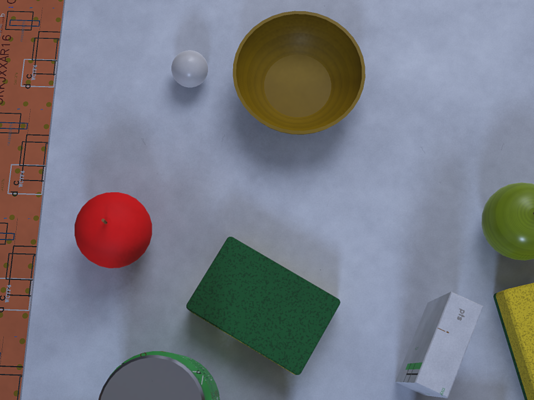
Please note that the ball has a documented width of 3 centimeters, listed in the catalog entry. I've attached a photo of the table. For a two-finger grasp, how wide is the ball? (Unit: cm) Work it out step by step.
Physical size ≈ 3.0 cm (your figure)
Answer: 3.0 cm
